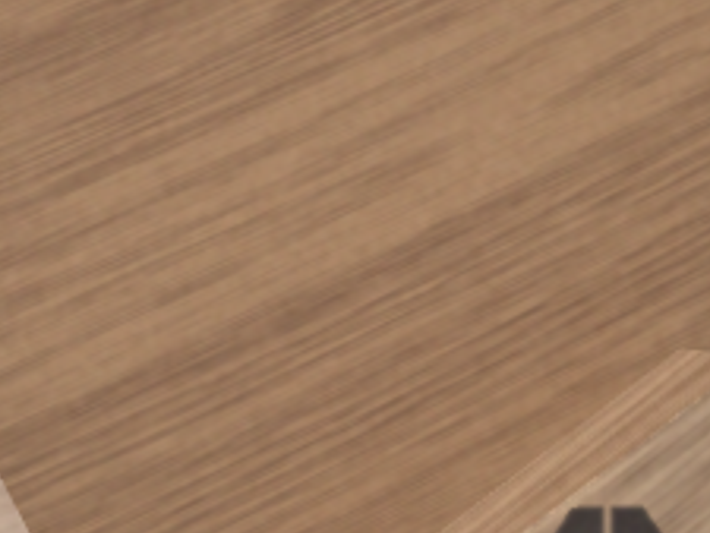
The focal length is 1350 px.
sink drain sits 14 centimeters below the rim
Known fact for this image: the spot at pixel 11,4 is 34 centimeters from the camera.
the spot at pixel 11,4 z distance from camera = 34 centimeters
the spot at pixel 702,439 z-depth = 28 centimeters
